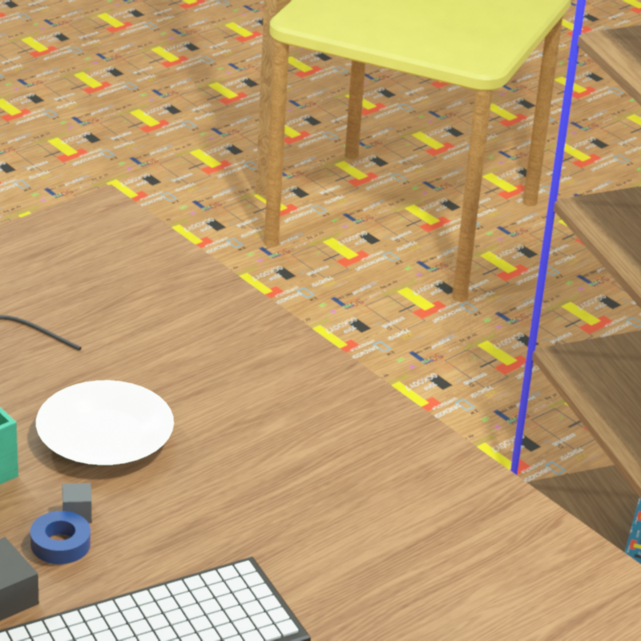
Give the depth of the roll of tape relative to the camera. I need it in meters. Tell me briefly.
Along the camera's viewing axis, the roll of tape is 2.05 m out.
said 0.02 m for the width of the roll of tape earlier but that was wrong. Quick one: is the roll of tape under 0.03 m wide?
Nope.
